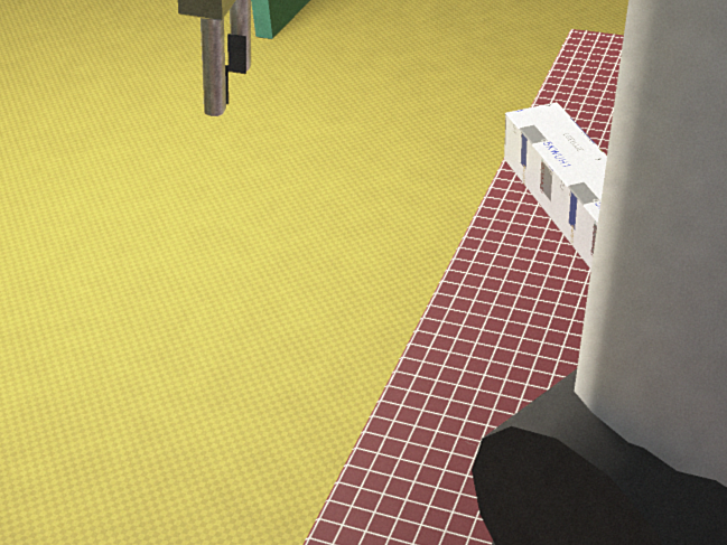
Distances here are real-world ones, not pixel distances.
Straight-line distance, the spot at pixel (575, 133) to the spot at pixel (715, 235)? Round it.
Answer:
44 centimeters
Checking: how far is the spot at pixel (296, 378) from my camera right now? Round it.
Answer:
196 centimeters
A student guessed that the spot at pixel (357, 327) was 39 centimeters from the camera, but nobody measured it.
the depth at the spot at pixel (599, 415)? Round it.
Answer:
37 centimeters
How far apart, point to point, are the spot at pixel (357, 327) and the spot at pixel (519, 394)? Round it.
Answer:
148 centimeters
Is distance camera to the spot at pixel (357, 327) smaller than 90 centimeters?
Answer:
no
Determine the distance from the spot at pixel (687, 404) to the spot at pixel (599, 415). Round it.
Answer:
4 centimeters
